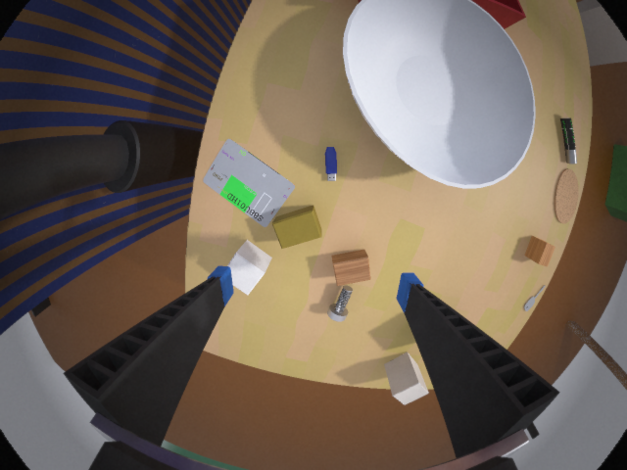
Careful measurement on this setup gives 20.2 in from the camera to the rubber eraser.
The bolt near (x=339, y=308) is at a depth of 9.6 in.
